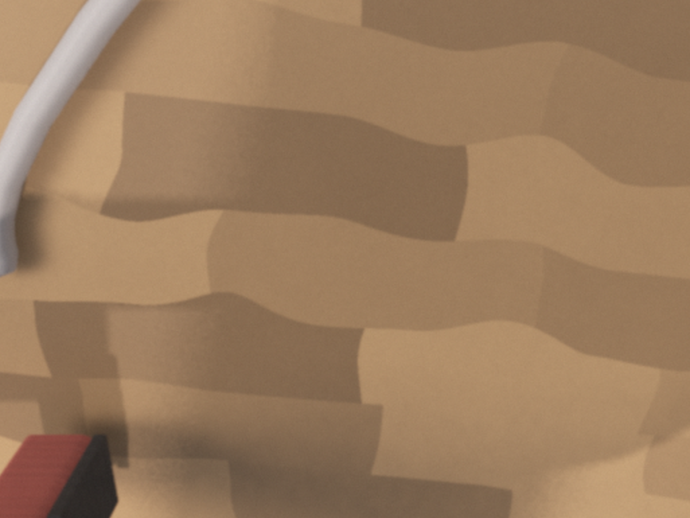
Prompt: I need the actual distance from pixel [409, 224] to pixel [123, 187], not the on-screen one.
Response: 1.3 inches

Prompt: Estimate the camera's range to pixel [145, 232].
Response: 4 inches

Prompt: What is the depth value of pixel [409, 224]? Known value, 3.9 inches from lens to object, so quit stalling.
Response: 3.9 inches

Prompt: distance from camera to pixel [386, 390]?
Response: 4.3 inches

